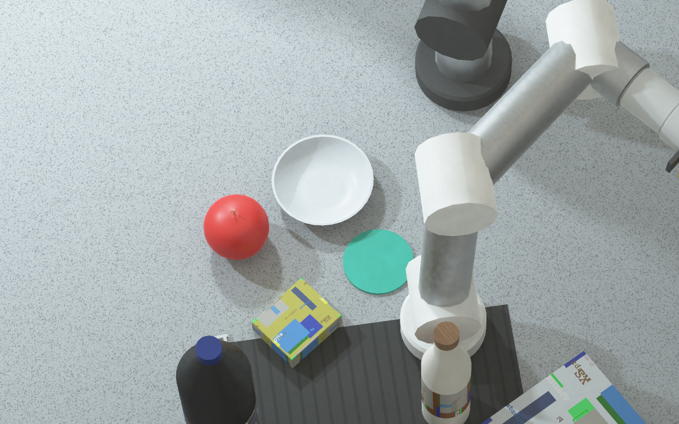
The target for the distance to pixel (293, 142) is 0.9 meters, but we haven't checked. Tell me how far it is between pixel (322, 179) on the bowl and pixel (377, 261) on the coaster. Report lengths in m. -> 0.14
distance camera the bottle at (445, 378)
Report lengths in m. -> 3.13
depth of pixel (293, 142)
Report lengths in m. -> 3.45
